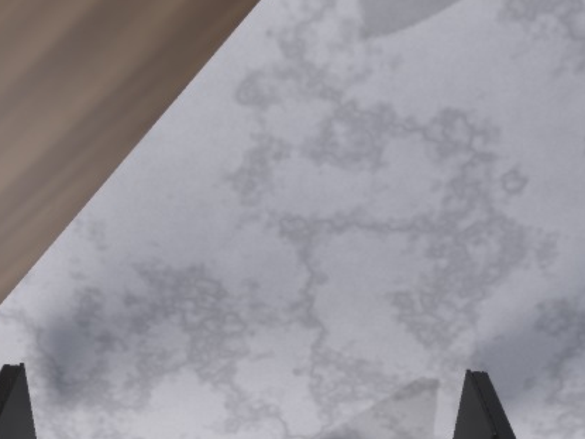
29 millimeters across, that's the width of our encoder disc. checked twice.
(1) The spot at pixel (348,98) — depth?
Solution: Close to 136 millimeters.
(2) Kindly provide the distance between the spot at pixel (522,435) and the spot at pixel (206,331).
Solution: My estimate is 77 millimeters.
